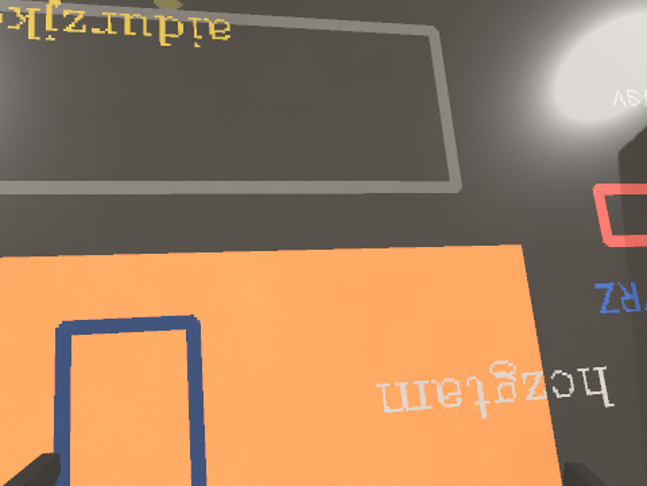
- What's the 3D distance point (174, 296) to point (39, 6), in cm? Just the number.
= 8.4
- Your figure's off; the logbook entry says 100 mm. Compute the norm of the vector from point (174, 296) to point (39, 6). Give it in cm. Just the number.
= 10
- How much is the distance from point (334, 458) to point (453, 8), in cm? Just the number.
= 16.1
